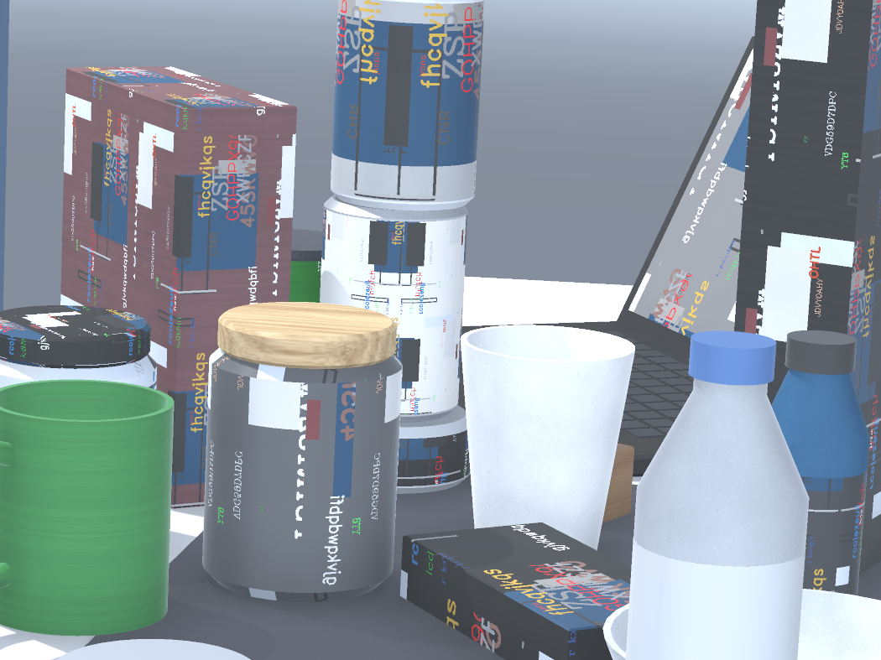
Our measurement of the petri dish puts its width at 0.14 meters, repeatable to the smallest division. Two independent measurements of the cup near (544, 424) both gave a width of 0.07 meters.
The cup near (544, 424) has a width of 0.07 meters.
